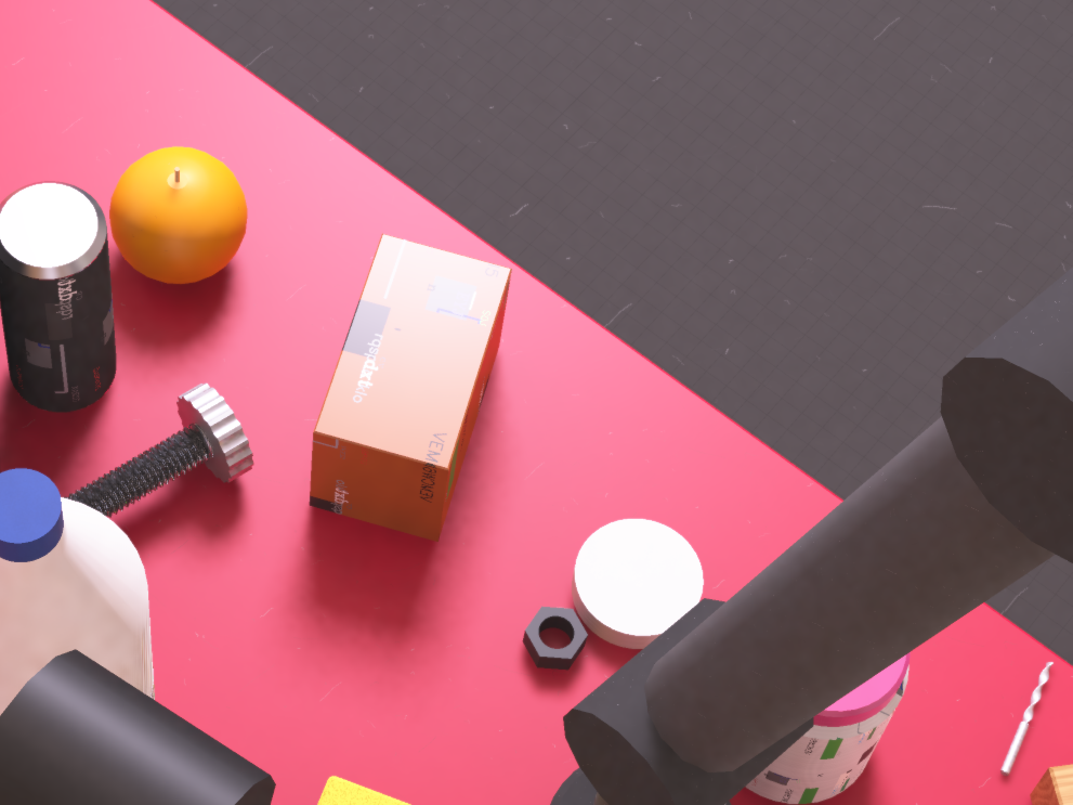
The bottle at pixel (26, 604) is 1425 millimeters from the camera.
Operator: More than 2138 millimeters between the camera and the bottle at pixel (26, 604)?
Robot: Nope
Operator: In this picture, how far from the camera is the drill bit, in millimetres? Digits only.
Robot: 1826
